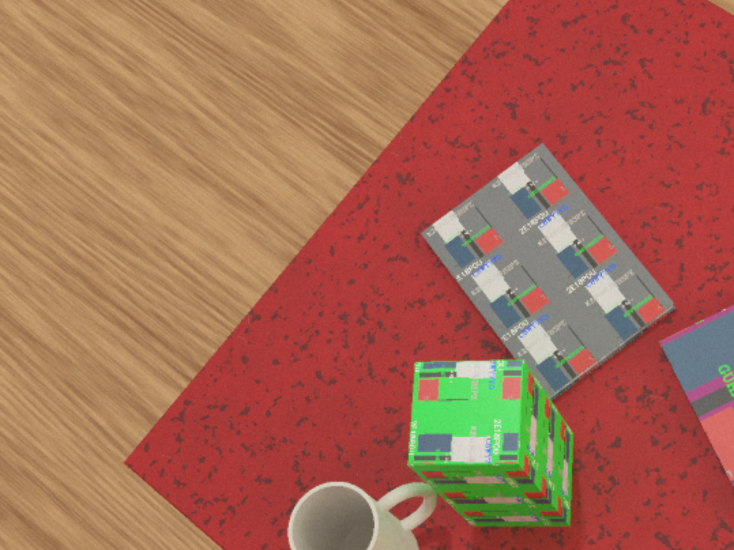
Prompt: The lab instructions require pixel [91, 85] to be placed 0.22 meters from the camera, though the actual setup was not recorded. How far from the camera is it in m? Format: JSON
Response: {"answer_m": 2.37}

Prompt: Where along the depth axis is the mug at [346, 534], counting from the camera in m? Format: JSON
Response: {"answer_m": 1.28}

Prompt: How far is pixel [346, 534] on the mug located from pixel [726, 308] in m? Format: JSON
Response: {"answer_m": 0.33}

